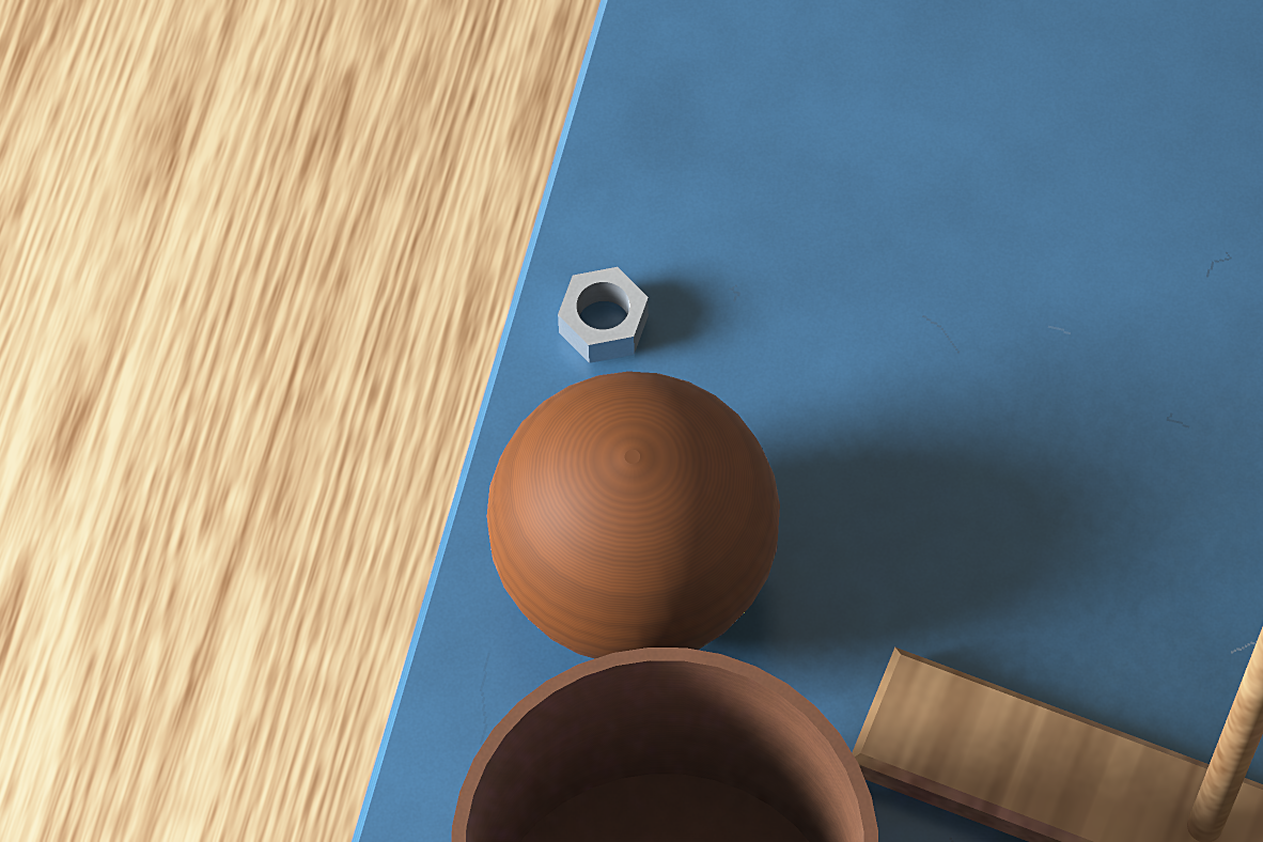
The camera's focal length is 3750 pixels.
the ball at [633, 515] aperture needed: 65mm
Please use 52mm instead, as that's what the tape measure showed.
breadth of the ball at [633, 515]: 52mm
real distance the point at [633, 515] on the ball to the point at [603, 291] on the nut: 83mm
